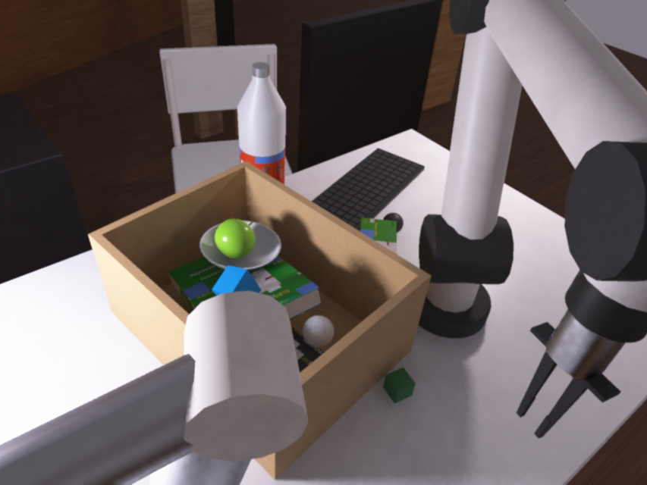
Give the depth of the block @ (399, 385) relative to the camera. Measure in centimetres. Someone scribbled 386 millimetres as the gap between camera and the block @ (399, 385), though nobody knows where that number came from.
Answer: It's 77.7cm away.
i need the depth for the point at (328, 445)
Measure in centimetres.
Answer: 73.4cm.
